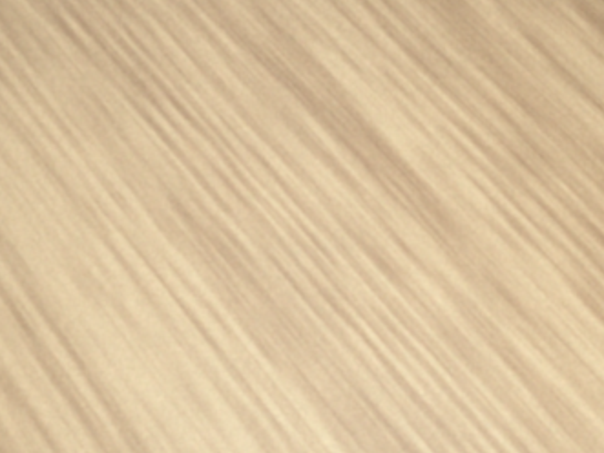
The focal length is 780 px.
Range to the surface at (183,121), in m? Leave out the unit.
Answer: 0.519
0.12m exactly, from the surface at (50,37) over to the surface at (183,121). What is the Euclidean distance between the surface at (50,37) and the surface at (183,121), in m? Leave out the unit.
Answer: 0.12
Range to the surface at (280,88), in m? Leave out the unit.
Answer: 0.571
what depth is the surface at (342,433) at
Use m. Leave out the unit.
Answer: 0.457
